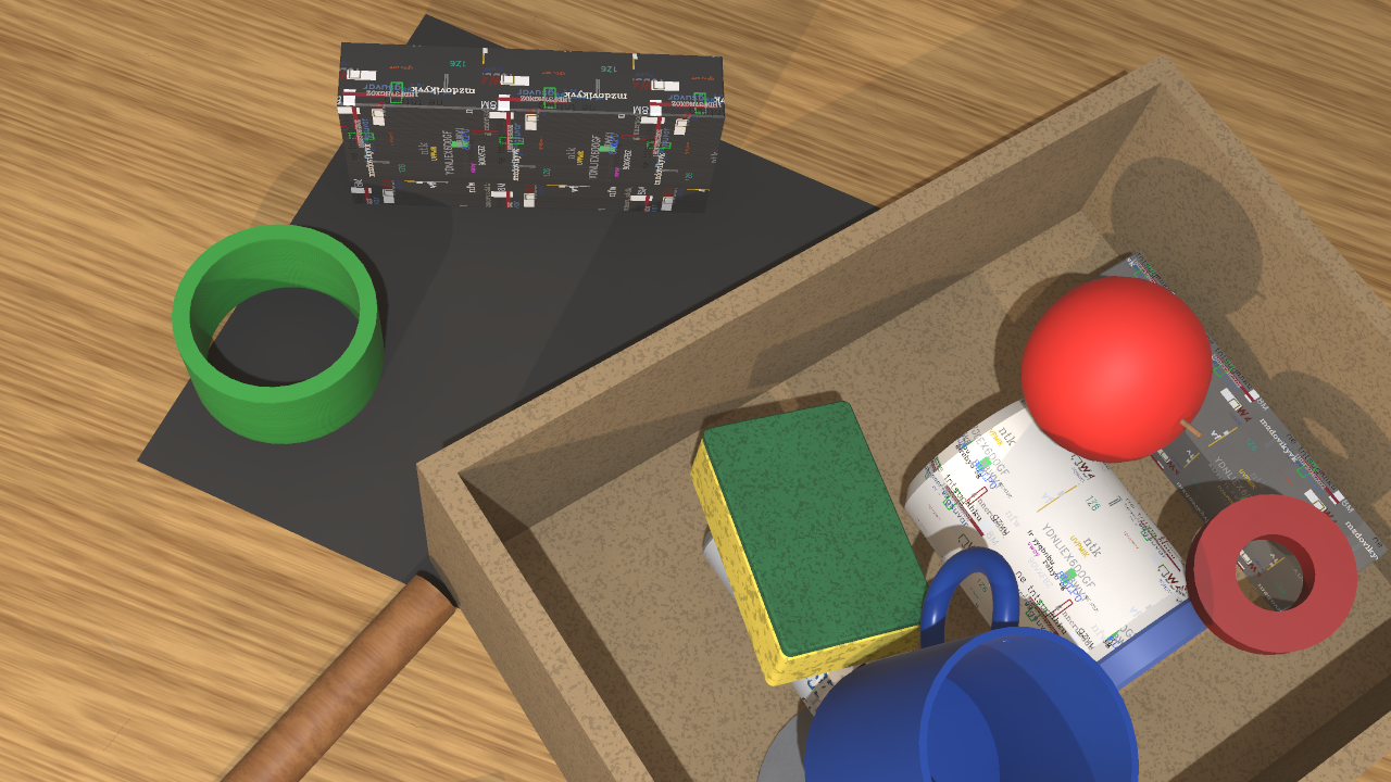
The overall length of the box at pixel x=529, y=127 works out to 178 millimeters.
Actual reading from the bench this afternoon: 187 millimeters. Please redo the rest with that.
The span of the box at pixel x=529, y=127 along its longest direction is 187 millimeters.
